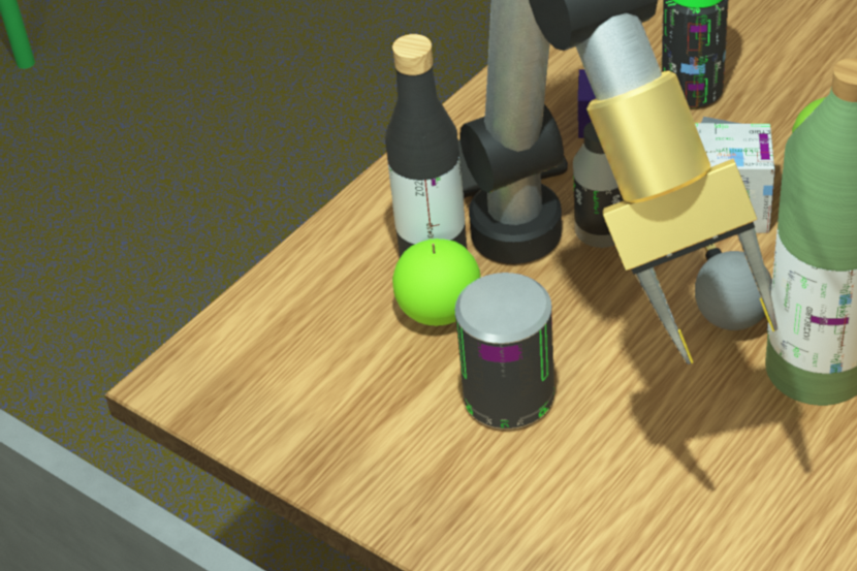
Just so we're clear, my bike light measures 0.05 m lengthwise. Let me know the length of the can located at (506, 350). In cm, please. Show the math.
Distance from the camera: about 131.1 cm
Endpoints: (502, 273), (508, 428)
Apparent size = sqrt((508 - 502)^2 + (428 - 273)^2) = 155 px
Focal length: about 1670 px
True size = distance from the camera * apparent size / focal length = 131.1 * 155 / 1670 = 12.2 cm
